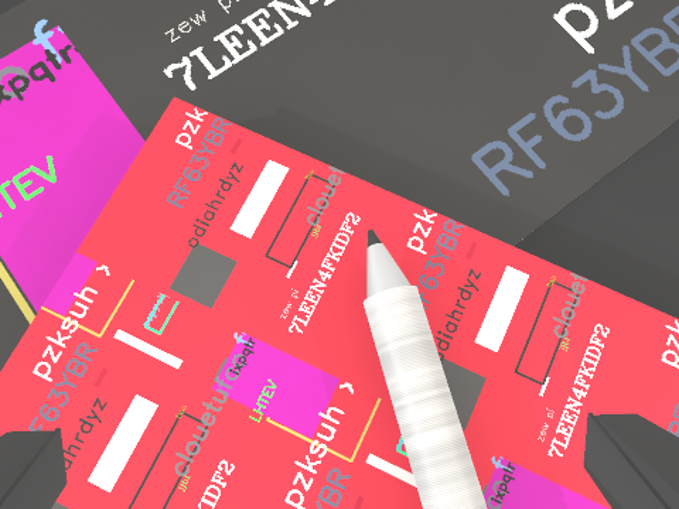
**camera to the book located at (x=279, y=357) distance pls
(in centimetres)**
21.4

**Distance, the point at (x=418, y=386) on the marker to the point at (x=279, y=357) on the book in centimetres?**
4.6

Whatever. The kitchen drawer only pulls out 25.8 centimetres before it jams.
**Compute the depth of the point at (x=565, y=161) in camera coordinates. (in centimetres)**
25.6

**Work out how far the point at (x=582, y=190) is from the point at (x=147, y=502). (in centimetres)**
18.4

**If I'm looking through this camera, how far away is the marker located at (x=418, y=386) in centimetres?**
19.3

